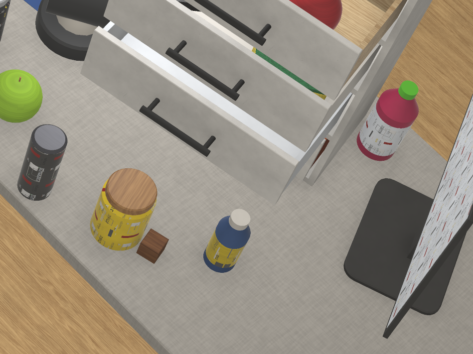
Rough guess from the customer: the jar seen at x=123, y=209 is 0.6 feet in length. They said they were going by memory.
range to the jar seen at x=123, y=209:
7.4 feet
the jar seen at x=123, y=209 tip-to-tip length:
0.4 feet
